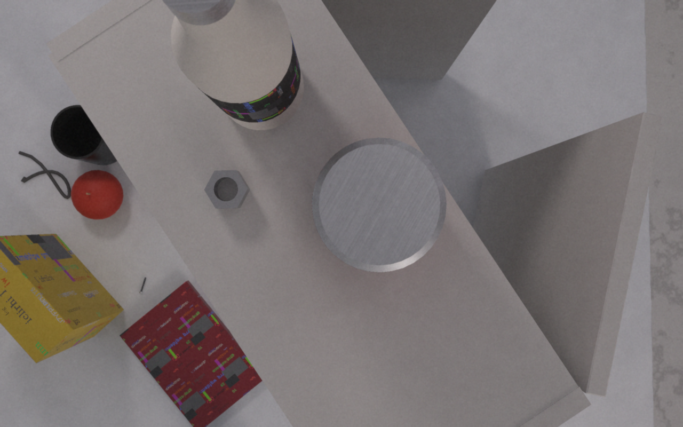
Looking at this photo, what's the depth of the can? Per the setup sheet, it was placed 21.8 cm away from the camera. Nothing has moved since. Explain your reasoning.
Distance from the camera ≈ 21.8 cm, as given
So the depth is 21.8 cm.
